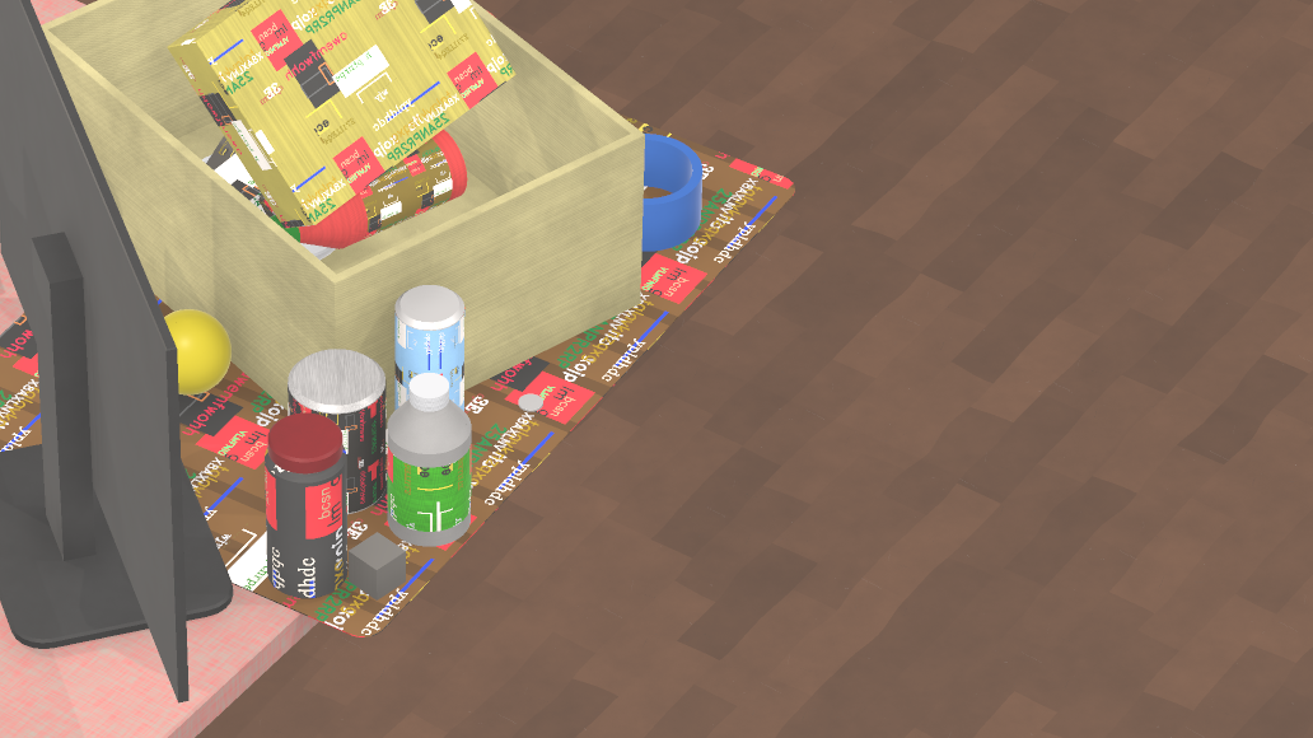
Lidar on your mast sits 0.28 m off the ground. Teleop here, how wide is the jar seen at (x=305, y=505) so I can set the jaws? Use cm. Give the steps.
Depth ≈ 452.2 cm
Opposite edges: (266, 505), (346, 505)
Apparent span = 346 − 266 = 80 px
Focal length ≈ 6110 px
Physical span = depth × apparent span / focal length = 452.2 × 80 / 6110 = 5.9 cm
